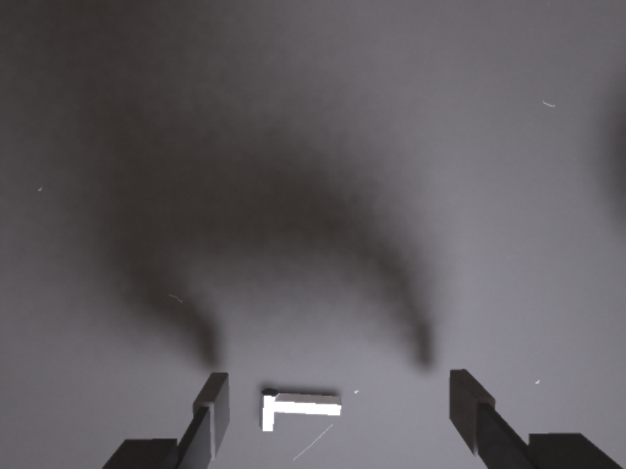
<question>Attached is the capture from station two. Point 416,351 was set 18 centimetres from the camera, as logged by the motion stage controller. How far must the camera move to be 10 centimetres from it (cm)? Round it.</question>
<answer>8 centimetres</answer>
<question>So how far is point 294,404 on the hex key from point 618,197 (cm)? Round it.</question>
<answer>about 17 centimetres</answer>
